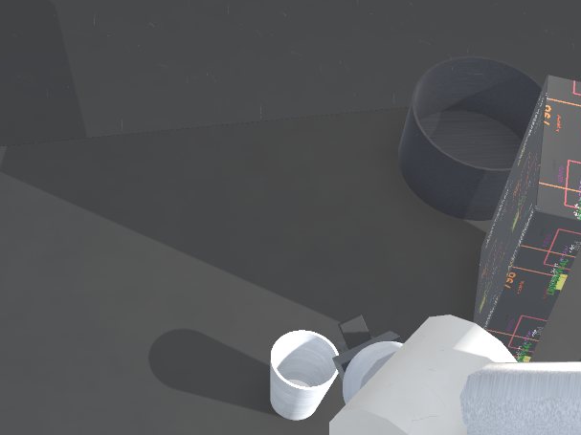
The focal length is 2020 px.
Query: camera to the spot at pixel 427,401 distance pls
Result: roughly 1.4 m
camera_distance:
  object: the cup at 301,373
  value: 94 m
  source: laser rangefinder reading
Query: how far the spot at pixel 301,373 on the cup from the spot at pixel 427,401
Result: roughly 0.7 m
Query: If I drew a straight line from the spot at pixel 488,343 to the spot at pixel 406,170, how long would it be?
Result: roughly 0.9 m
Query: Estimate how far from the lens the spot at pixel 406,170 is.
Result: roughly 2.3 m
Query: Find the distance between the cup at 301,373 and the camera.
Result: Roughly 2.1 m. The 94 m figure must have the wrong number or unit.
